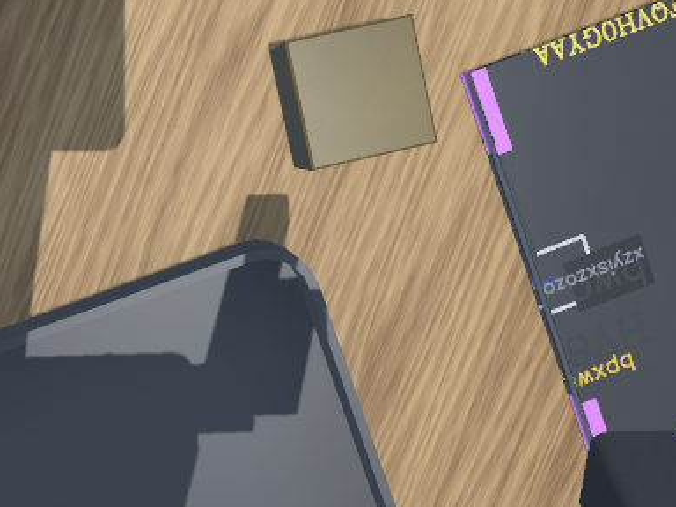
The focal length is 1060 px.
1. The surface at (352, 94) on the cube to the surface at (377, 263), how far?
About 73mm.
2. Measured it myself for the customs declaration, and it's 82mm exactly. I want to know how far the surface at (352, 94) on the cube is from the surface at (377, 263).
82mm.
